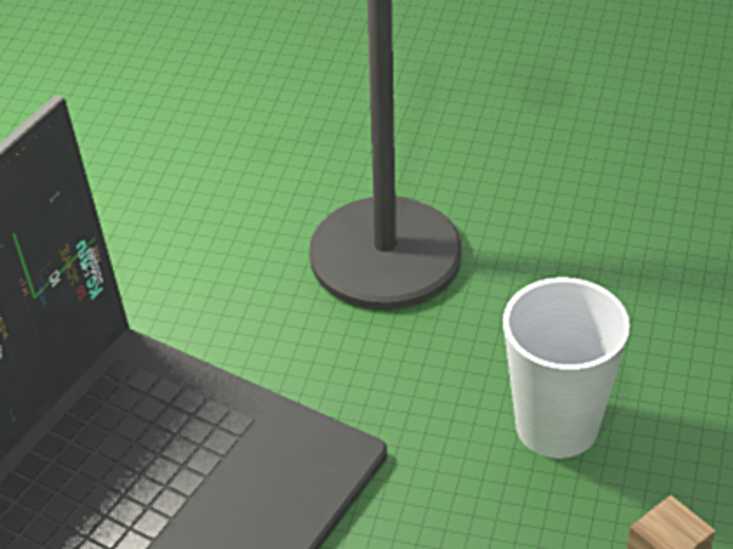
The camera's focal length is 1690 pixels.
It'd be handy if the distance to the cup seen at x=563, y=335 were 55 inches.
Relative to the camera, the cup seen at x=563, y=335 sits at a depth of 43 inches.
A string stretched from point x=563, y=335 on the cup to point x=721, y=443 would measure 5 inches.
